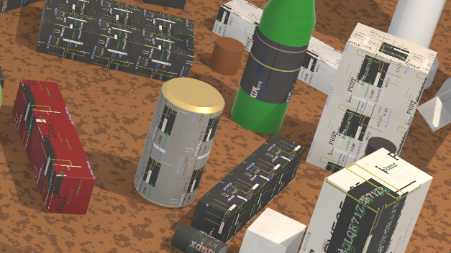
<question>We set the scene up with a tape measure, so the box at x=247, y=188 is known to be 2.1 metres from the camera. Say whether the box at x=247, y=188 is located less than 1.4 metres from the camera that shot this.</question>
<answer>no</answer>
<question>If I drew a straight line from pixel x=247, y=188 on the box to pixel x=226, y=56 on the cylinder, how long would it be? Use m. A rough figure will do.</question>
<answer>0.4 metres</answer>
